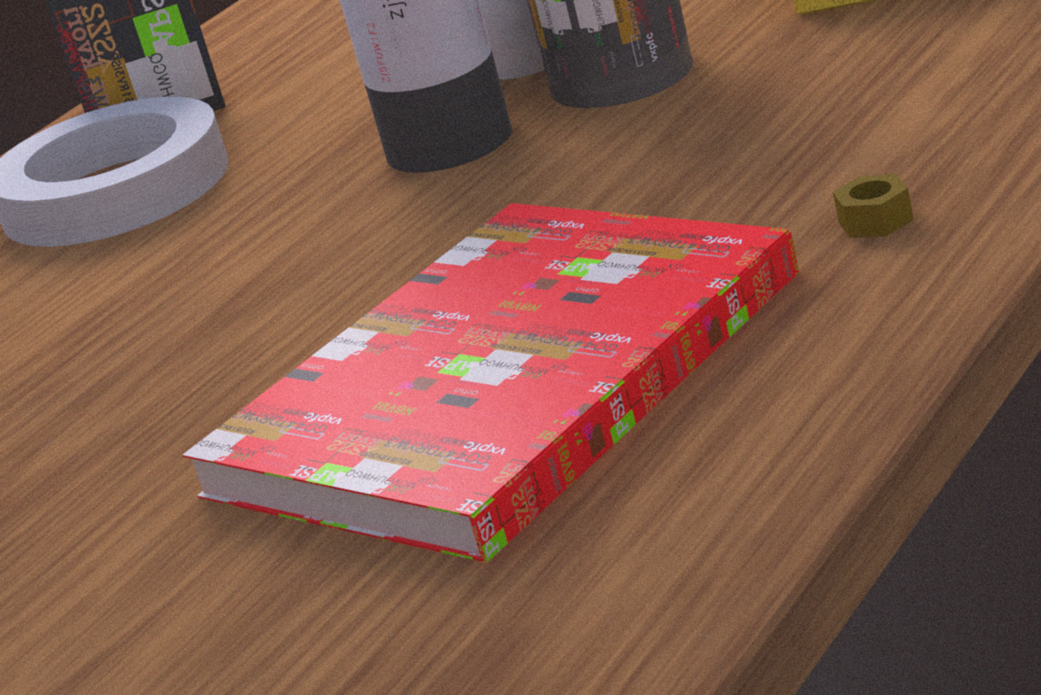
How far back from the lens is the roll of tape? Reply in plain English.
Roughly 103 cm.
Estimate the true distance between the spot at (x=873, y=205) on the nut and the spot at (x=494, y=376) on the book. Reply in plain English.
16.6 cm or so.
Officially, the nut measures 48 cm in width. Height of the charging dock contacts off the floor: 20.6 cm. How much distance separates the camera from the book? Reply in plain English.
Roughly 78.5 cm from the viewpoint.
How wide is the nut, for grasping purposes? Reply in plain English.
About 2.8 cm, going by the photo. Is 48 cm a typo?
